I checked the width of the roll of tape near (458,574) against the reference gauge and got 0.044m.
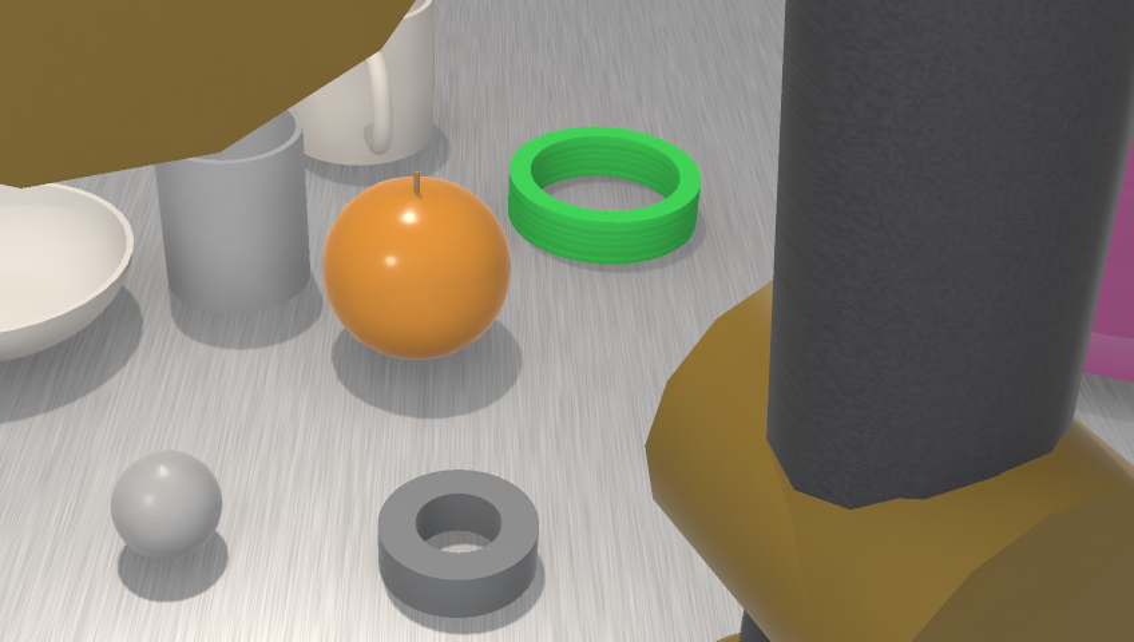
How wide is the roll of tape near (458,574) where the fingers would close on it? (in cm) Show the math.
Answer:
Actual span = 4.4 cm (given)
No estimate is needed, so the answer is 4.4 cm.
